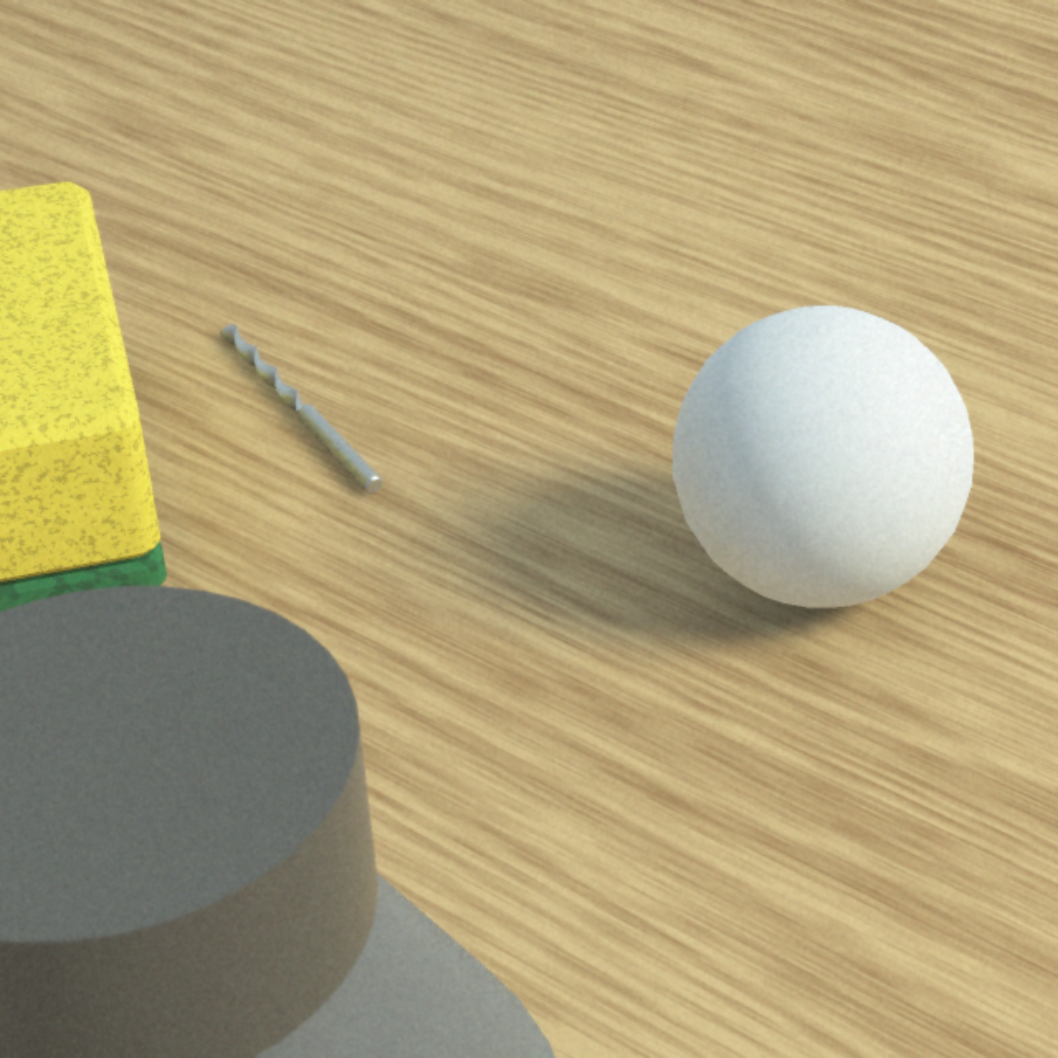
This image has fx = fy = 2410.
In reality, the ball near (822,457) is 4.1 cm wide.
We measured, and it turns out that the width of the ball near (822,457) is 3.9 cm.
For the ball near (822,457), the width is 3.9 cm.
